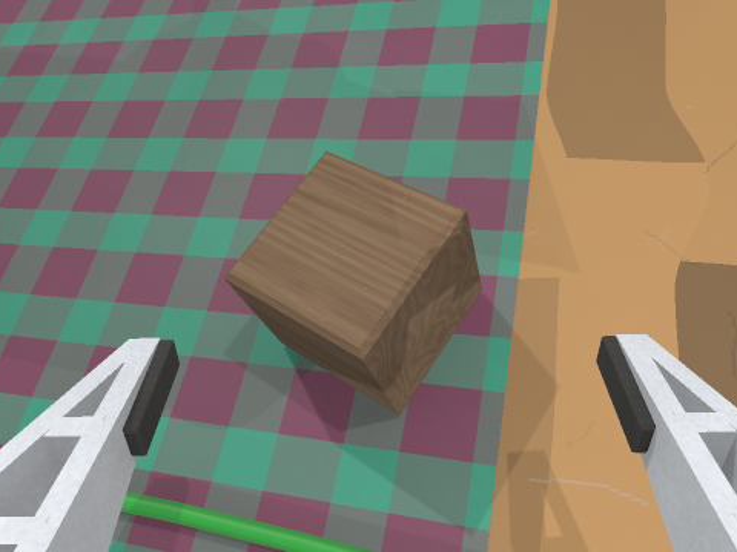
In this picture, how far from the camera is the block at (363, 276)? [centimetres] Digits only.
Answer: 13.8
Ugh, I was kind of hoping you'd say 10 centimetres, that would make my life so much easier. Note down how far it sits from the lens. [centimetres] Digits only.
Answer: 13.8
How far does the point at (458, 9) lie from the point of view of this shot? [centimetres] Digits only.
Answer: 22.9
